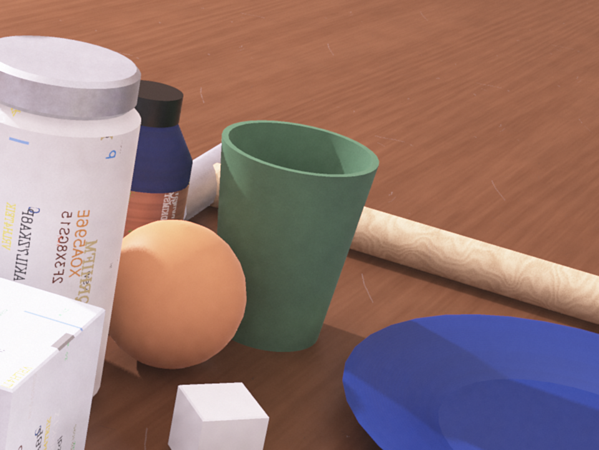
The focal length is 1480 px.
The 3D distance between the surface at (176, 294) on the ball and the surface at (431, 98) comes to 59cm.
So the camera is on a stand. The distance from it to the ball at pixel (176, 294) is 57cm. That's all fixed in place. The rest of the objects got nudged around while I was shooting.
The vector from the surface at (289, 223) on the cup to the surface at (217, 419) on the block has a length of 11cm.
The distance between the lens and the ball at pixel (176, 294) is 57cm.
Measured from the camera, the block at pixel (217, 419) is 52cm away.
